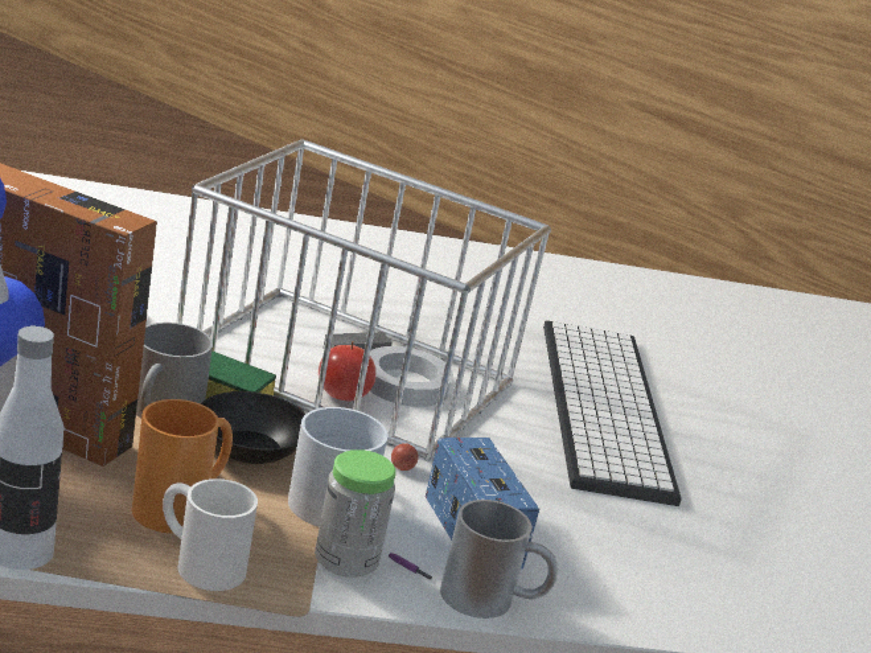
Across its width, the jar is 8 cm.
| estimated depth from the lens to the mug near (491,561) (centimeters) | 179 |
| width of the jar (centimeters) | 8 |
